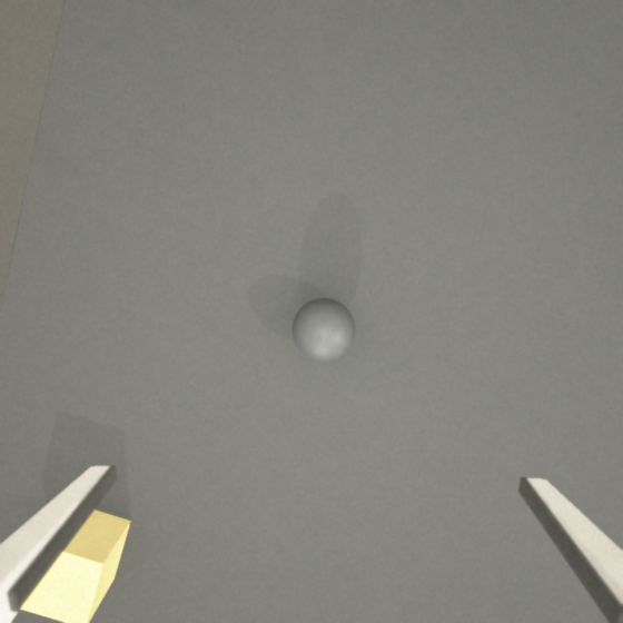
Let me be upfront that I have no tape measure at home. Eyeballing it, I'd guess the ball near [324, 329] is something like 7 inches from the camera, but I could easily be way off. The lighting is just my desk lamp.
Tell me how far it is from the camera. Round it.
Around 9 inches

